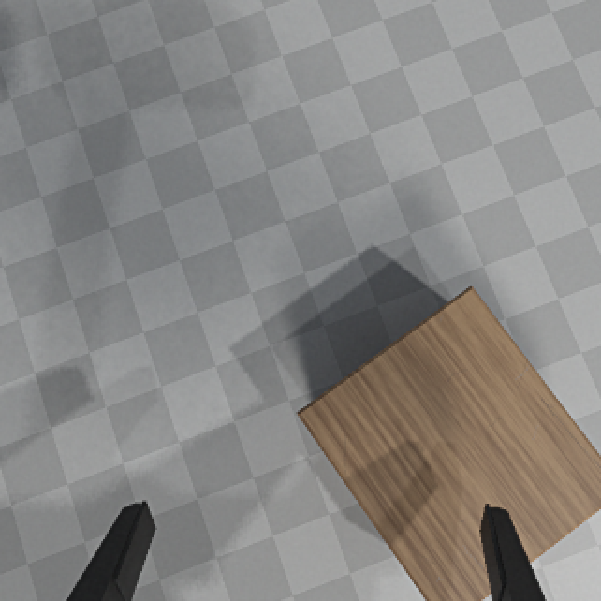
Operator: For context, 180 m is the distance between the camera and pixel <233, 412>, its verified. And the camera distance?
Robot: I think there's been a mix-up: it looks like 184 mm, not 180 m.
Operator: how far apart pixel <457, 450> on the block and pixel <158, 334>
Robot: Looks like 105 mm.
